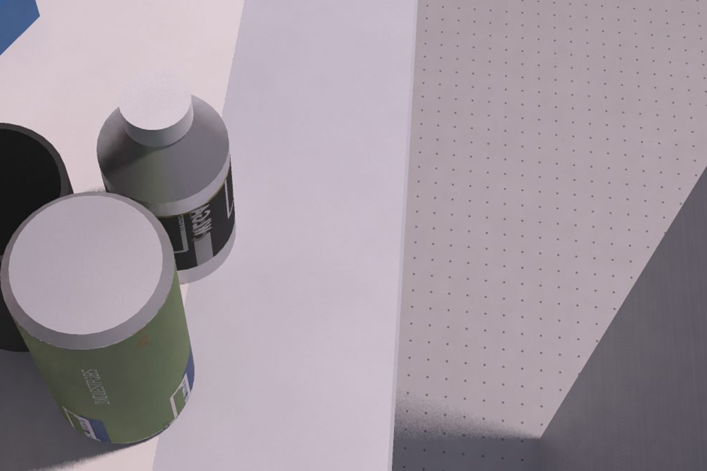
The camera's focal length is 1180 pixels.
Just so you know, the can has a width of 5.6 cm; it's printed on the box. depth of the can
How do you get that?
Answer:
Physical size = 5.6 cm (your figure)
Edges: (31, 353), (178, 280)
Size in pixels = sqrt((178 - 31)^2 + (353 - 280)^2) = 164 px
Distance = focal length * physical size / size in pixels = 1180 * 5.6 / 164 = 40.3 cm
